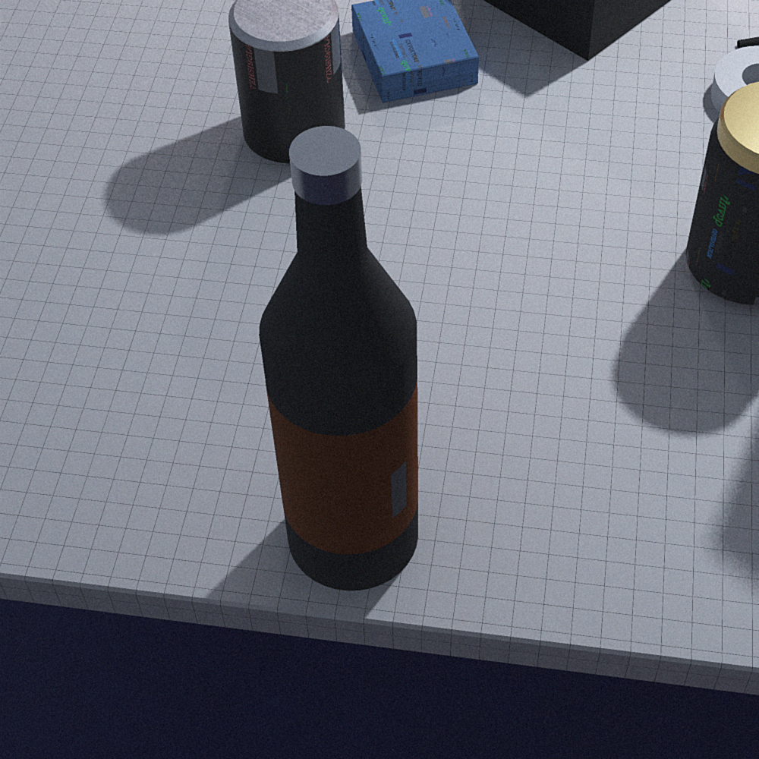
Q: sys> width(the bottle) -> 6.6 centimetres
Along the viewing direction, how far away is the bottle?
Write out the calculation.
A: Actual size = 6.6 cm (given)
Edges: (263, 358), (417, 357)
Apparent size = sqrt((417 - 263)**2 + (358 - 357)**2) = 154 px
Focal length ~ 1440 px
Distance = focal length * actual size / apparent size = 1440 * 6.6 / 154 = 61.7 cm
